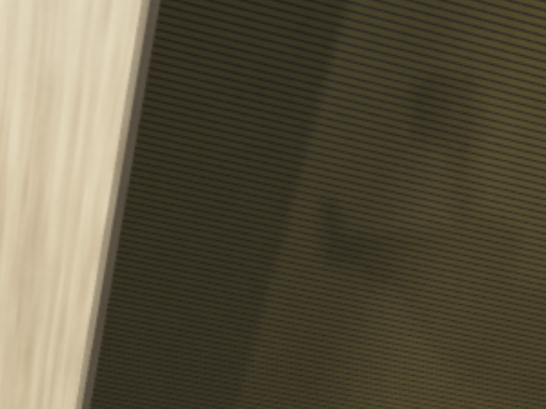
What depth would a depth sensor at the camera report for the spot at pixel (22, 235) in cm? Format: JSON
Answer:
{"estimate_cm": 19.9}
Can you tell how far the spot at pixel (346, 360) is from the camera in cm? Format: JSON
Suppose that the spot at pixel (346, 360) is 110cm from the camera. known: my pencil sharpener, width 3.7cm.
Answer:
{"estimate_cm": 110}
